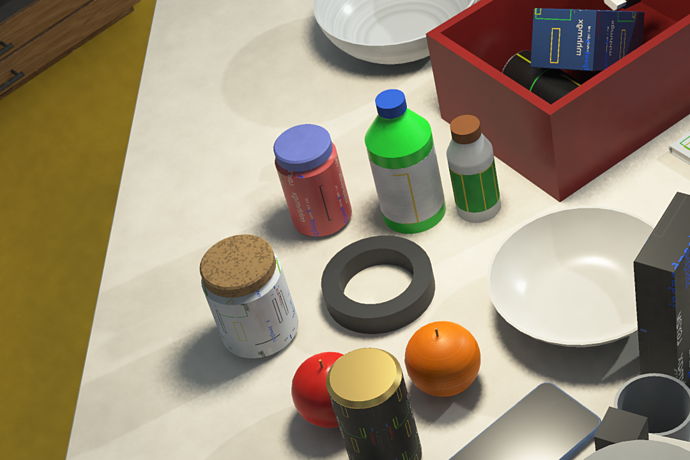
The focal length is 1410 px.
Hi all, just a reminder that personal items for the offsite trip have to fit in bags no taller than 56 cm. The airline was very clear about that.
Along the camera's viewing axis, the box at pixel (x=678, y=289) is 116 cm out.
